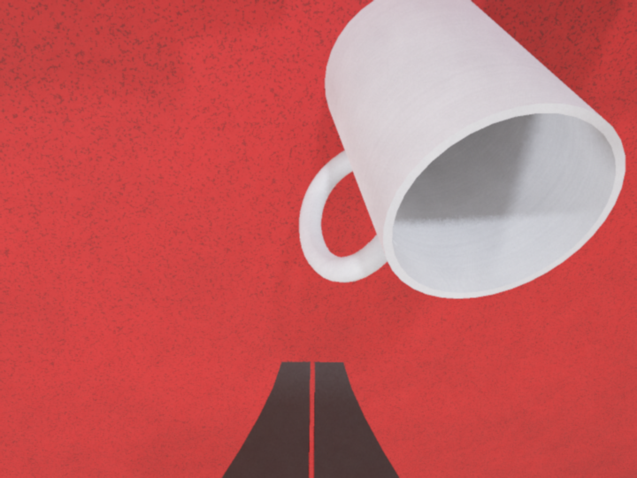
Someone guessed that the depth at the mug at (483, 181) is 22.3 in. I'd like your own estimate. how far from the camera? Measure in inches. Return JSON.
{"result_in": 9.2}
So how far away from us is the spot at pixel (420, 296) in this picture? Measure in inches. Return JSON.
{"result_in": 14.2}
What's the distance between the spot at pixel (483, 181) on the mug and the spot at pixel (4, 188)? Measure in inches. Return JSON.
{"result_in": 8.8}
